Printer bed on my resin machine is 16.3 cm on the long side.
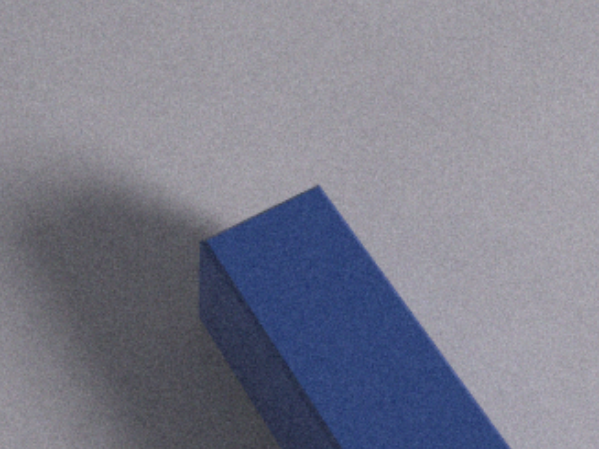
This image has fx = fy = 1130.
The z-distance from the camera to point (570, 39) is 34 cm.
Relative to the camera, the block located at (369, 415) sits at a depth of 23.1 cm.
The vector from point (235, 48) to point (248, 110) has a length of 2.3 cm.
